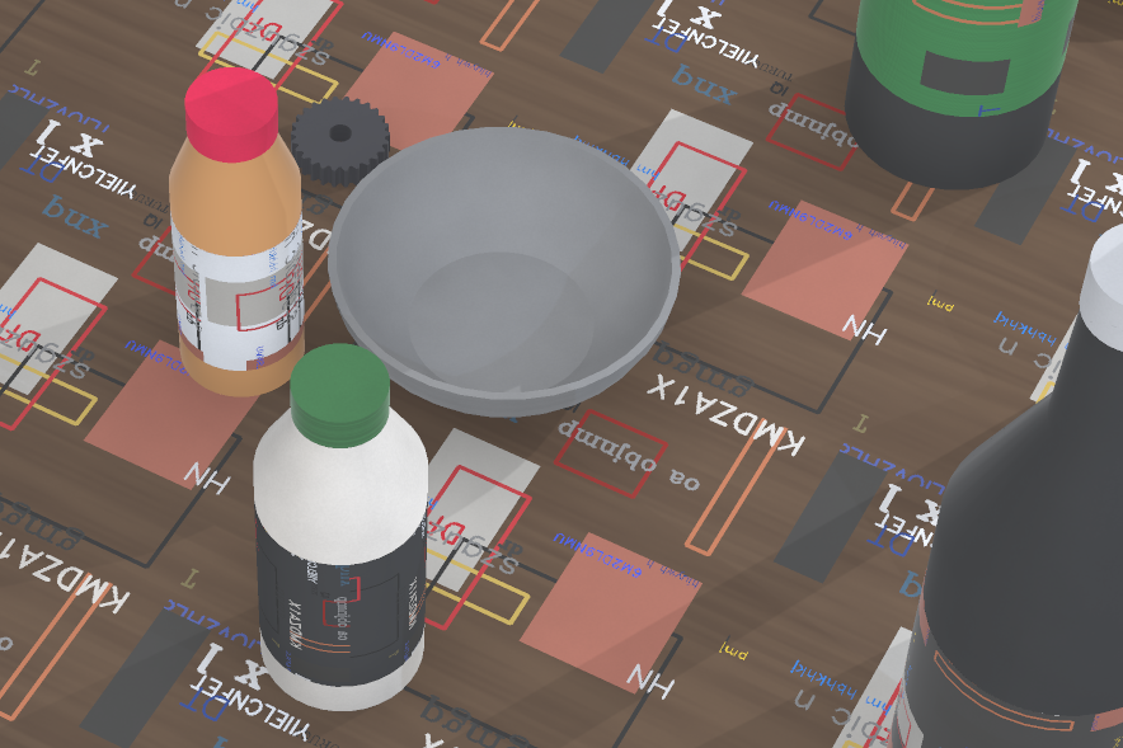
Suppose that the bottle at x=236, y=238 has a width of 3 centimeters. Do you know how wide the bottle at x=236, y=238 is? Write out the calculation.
Real size = 3.0 cm (from the question)
There's nothing to calculate: the width is 3.0 cm.
